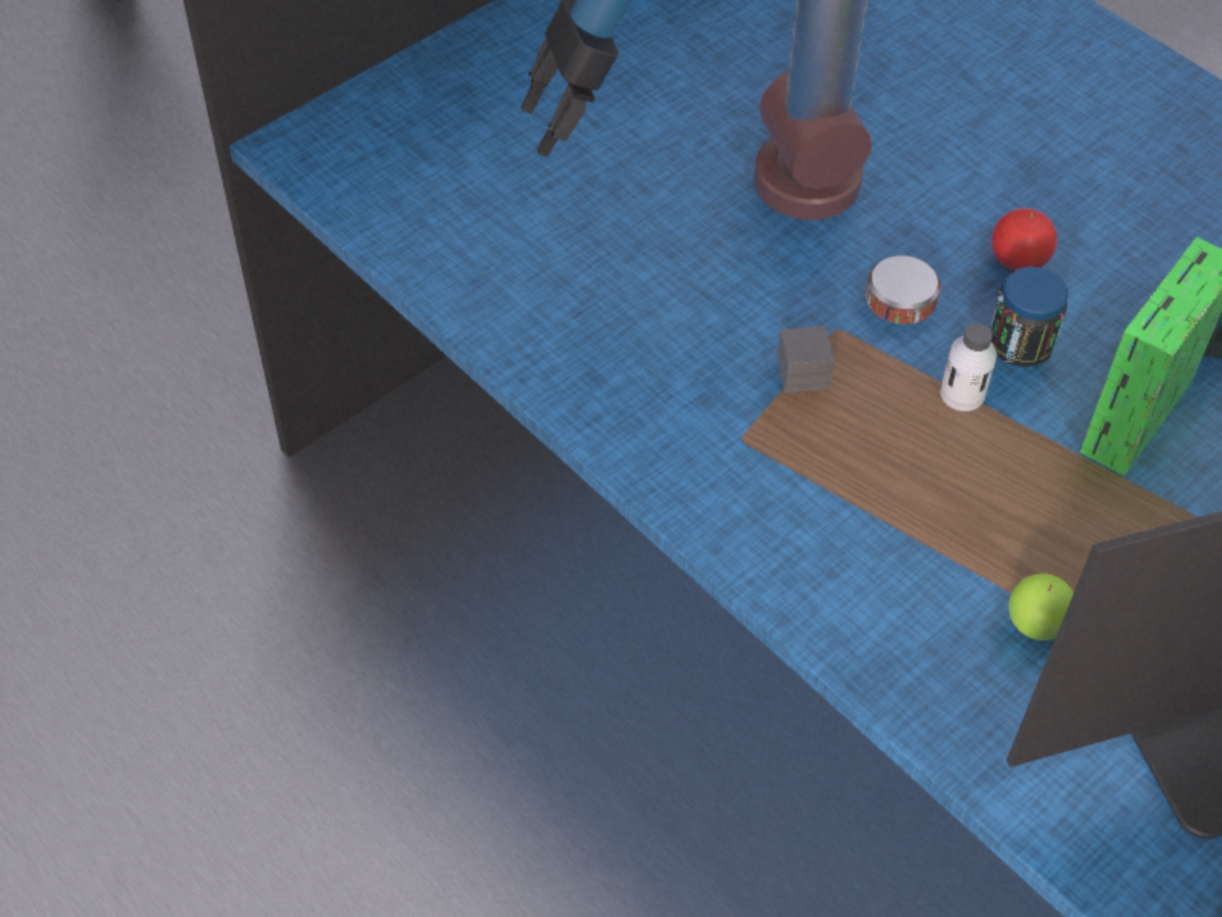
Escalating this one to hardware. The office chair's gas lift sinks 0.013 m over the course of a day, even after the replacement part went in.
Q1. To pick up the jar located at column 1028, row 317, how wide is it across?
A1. 0.08 m

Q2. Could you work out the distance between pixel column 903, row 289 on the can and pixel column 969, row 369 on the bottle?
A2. 0.17 m

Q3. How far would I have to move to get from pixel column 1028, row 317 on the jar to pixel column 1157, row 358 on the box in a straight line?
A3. 0.2 m

